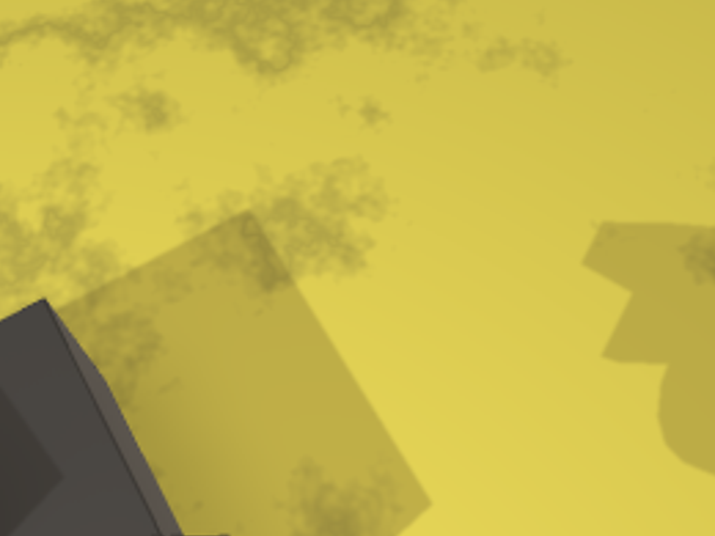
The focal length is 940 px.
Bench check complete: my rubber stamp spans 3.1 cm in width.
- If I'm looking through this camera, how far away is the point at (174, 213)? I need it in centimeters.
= 32.9
